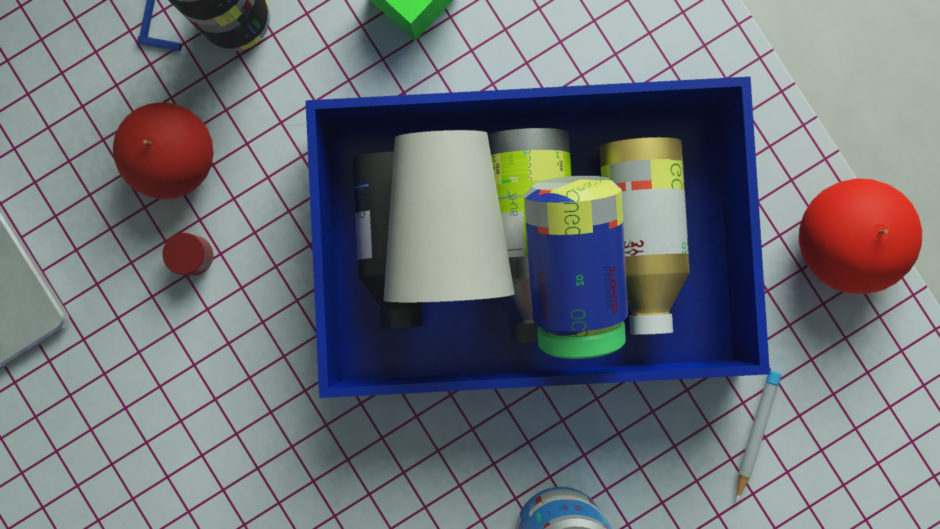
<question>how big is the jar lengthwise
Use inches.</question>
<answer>4.6 inches</answer>
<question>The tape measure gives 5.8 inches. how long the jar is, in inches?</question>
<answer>5.8 inches</answer>
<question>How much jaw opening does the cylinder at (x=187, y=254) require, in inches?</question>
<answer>1.8 inches</answer>
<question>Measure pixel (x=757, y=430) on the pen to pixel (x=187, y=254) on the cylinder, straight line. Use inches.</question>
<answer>21.6 inches</answer>
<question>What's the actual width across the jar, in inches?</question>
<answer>3.1 inches</answer>
